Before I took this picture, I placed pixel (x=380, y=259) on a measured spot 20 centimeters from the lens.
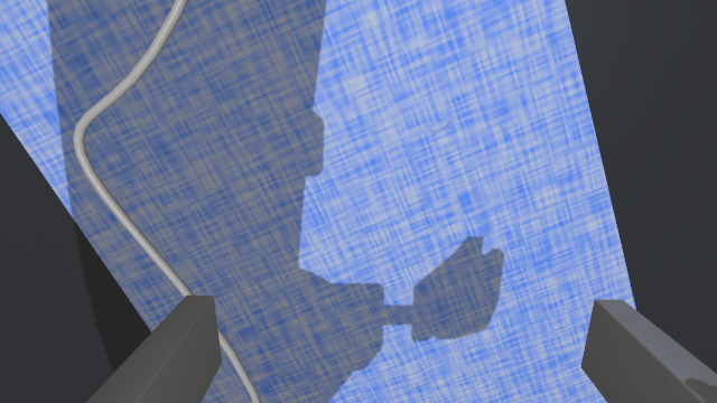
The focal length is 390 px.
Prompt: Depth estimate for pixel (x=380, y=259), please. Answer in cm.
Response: The distance between the lens and pixel (x=380, y=259) is 20 centimeters.

